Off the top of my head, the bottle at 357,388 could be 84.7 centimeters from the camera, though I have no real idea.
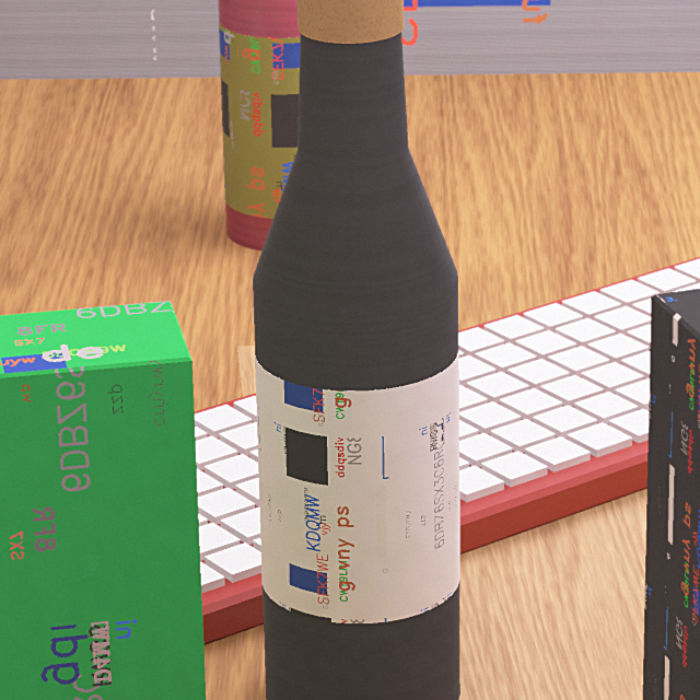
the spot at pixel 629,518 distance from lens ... 111.6 centimeters
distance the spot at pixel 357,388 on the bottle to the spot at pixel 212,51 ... 64.2 centimeters
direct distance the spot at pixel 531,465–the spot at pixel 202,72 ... 49.3 centimeters
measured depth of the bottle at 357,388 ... 93.5 centimeters
